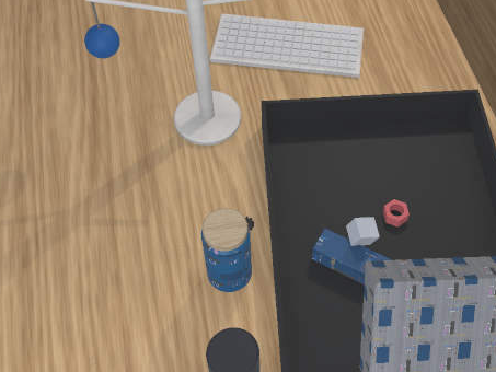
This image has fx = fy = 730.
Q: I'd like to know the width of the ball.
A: 2.2 inches
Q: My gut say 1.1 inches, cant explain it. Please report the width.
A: 2.2 inches
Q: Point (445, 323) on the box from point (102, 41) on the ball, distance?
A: 26.8 inches
